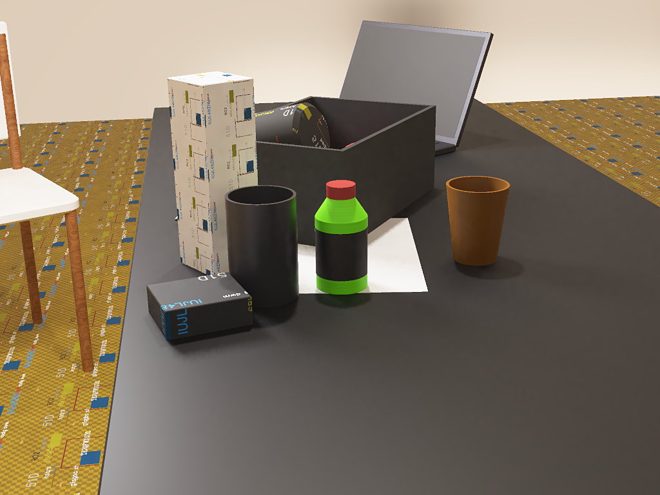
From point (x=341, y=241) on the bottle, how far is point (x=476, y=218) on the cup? Approx. 16.6 centimetres
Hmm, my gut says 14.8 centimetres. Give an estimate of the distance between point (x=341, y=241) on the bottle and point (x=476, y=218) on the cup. Approx. 16.6 centimetres
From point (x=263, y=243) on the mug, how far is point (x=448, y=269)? Approx. 23 centimetres
